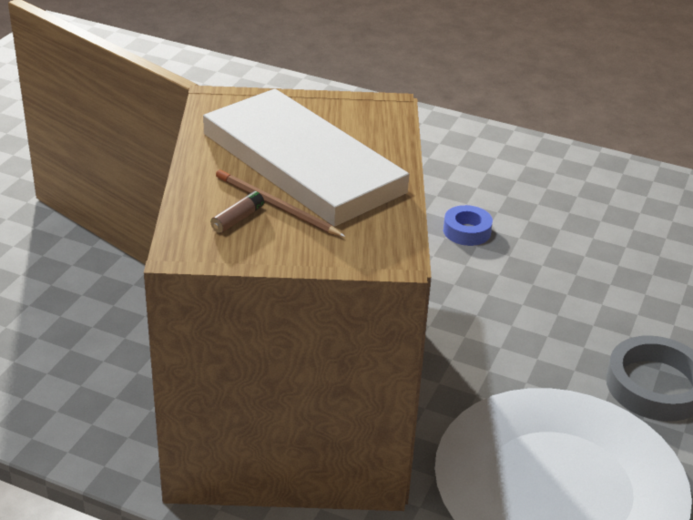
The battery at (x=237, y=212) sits 928 mm from the camera.
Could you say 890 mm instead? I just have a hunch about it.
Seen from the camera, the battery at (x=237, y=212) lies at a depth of 928 mm.
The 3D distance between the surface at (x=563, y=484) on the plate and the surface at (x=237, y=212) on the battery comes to 401 mm.
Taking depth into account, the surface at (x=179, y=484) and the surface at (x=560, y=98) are 2609 mm apart.
